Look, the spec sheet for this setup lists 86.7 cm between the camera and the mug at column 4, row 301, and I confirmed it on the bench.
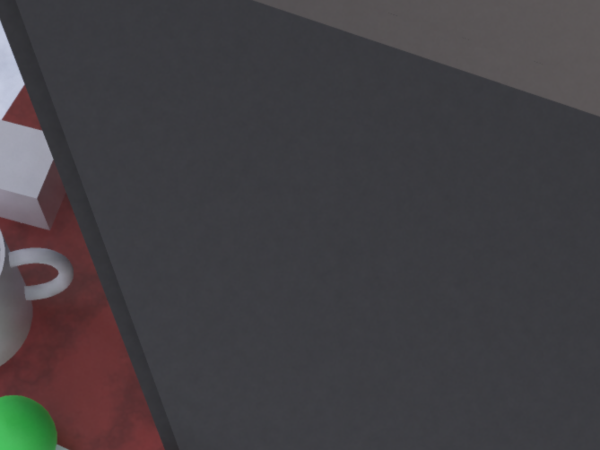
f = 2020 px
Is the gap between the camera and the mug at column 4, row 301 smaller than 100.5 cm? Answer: yes
